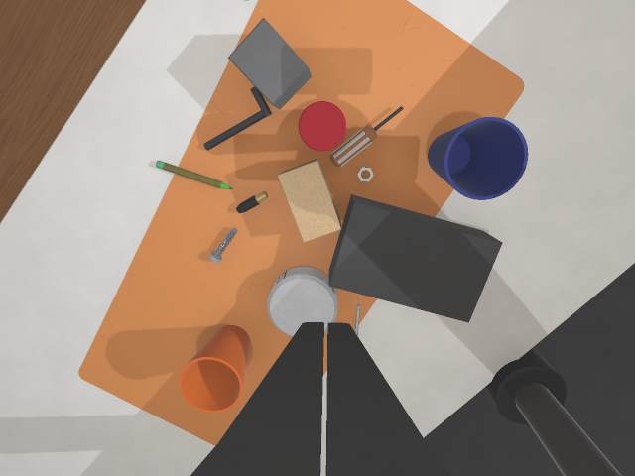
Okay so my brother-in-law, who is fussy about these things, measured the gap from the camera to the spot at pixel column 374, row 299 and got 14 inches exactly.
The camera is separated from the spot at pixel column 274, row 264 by 13.8 inches.
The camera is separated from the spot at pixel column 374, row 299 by 14 inches.
